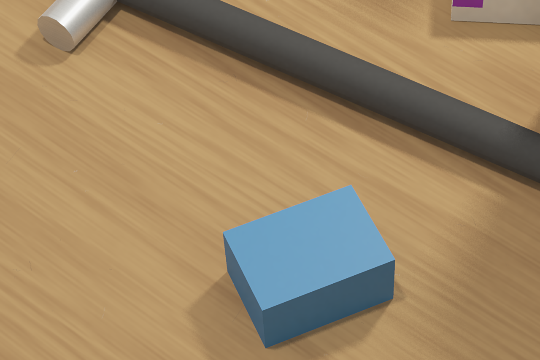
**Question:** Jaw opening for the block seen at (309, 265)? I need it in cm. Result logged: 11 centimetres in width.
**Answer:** 11 cm

